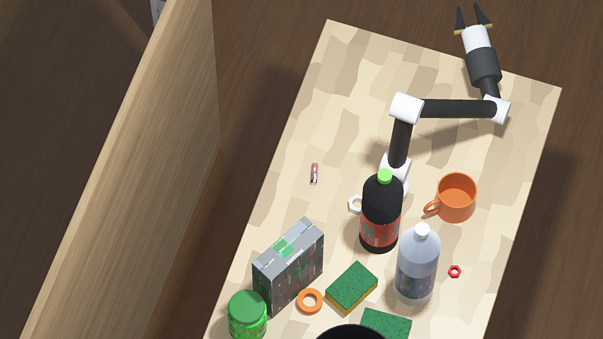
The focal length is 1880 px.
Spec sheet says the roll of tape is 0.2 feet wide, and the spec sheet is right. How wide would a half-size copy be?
0.1 feet

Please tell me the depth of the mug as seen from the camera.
15.3 feet

